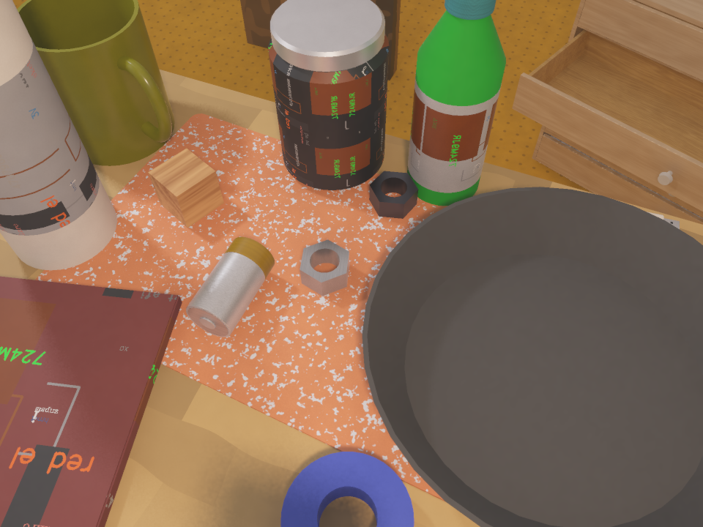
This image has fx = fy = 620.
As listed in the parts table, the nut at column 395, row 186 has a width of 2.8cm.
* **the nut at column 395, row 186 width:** 2.8cm
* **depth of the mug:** 34.7cm
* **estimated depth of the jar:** 31.5cm
